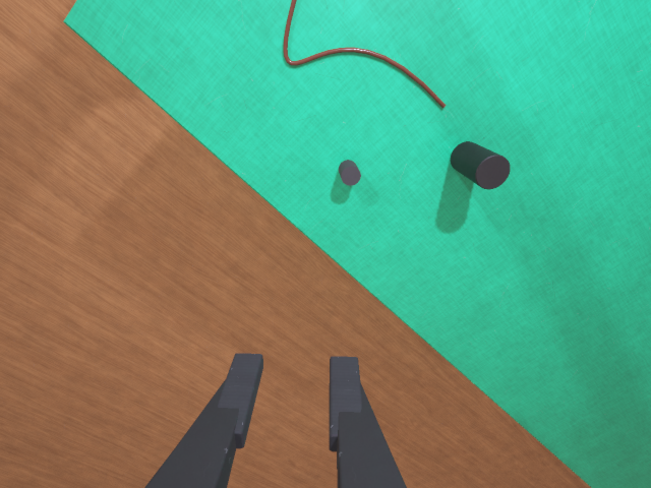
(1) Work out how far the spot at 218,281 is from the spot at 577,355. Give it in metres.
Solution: Approx. 1.058 m
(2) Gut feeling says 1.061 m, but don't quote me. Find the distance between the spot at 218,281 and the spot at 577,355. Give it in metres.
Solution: Approx. 1.058 m
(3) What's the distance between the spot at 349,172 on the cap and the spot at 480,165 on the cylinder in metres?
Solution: Approx. 0.122 m
